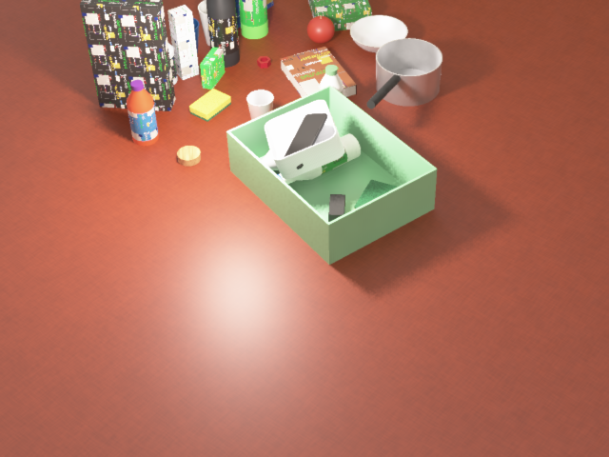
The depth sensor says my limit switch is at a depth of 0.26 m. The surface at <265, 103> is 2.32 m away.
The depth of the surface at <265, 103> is 2.32 m.
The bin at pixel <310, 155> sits 2.08 m from the camera.
